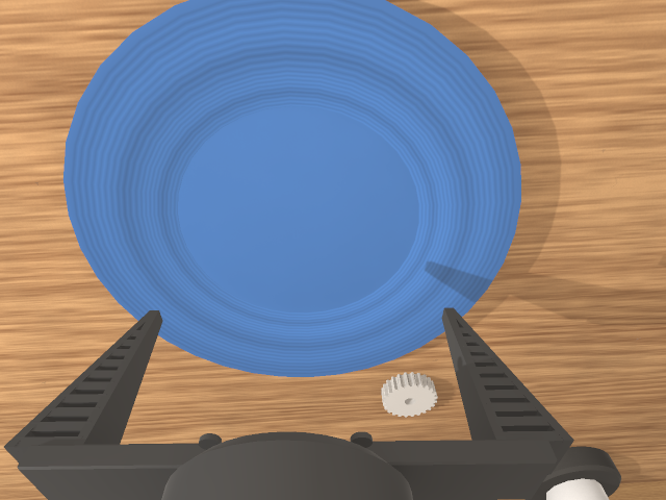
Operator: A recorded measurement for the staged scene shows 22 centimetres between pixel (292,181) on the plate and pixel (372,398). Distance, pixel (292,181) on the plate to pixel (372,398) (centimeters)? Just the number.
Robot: 22
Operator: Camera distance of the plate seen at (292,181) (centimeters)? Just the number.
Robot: 22.9
